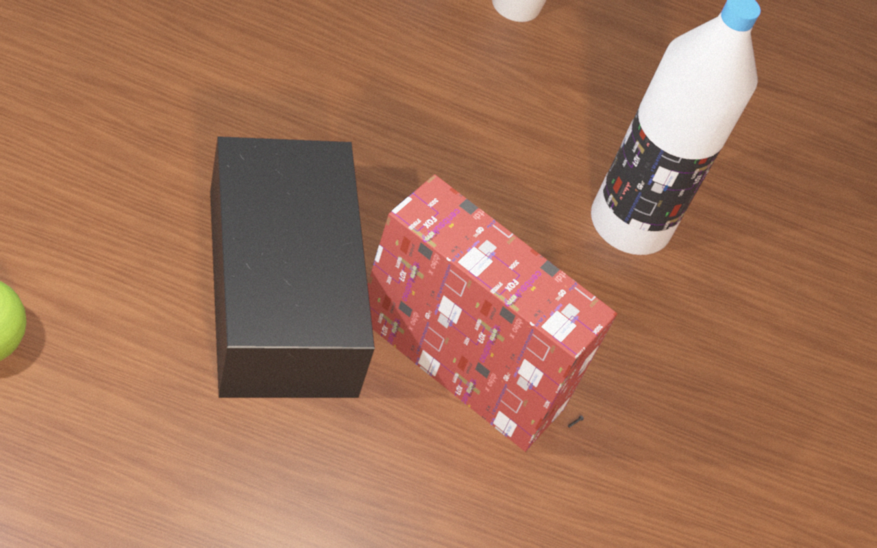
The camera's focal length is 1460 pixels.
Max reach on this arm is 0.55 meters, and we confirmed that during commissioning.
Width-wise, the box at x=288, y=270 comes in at 0.14 meters.
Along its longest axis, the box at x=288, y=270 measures 0.24 meters.
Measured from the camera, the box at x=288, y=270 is 1.29 meters away.
